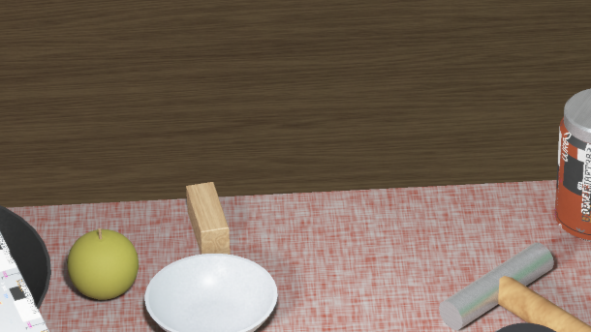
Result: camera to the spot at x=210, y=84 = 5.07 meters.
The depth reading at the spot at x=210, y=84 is 5.07 meters.
